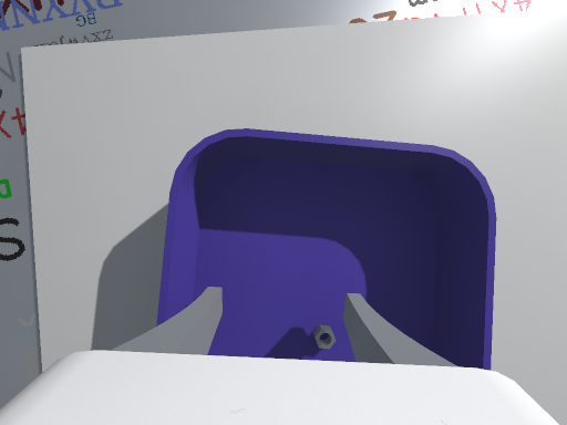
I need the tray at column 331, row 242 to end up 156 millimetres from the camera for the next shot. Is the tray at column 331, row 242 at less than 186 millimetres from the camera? Yes.
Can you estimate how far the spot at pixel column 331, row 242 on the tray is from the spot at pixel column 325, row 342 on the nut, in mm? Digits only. 52
